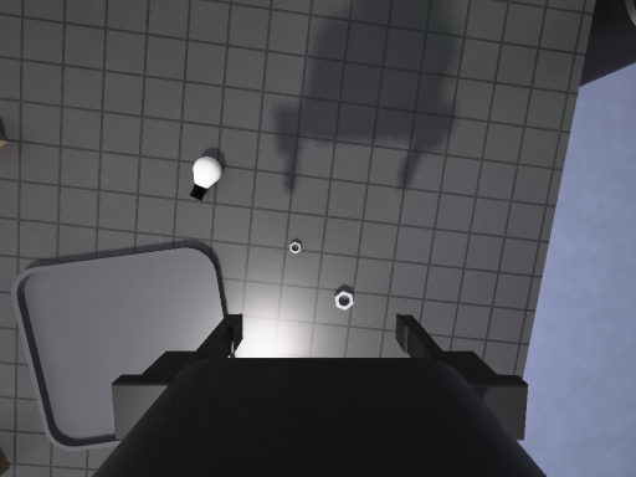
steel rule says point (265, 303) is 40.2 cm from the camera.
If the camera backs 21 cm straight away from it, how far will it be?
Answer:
61.2 cm.
